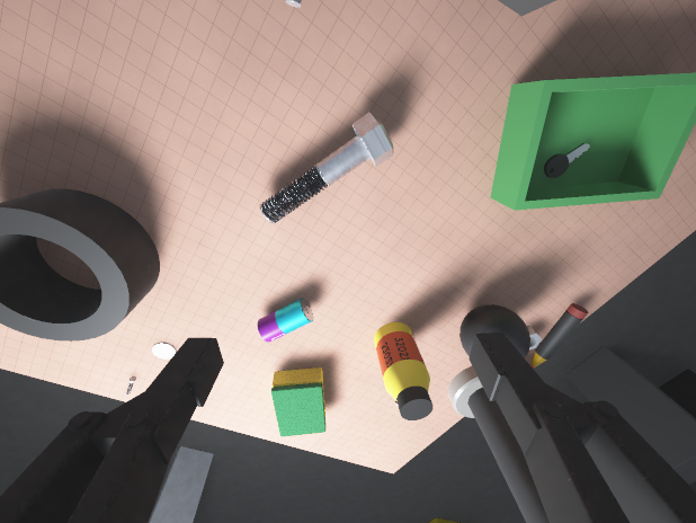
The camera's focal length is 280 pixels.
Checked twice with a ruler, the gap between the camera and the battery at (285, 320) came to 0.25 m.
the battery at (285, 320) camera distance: 0.25 m
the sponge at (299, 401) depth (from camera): 0.3 m
